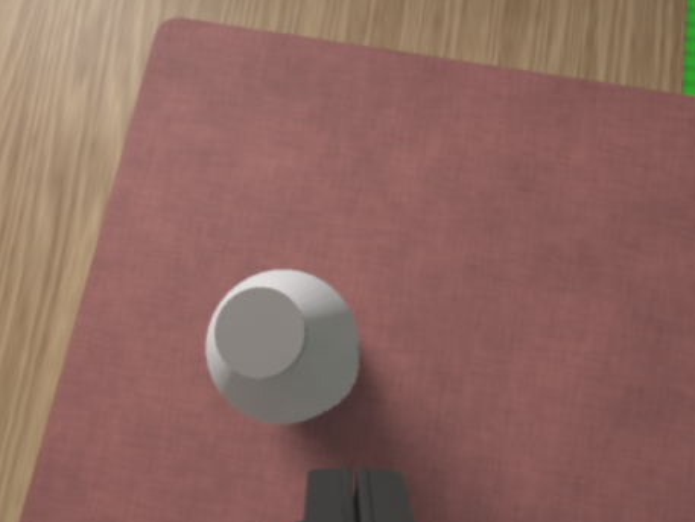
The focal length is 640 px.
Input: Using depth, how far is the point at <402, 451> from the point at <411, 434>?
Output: 1.2 centimetres
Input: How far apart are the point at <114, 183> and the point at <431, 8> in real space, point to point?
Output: 25.4 centimetres
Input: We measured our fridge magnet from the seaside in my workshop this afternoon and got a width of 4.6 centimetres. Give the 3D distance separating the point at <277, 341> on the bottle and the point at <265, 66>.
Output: 29.4 centimetres
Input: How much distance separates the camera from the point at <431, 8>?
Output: 45.7 centimetres
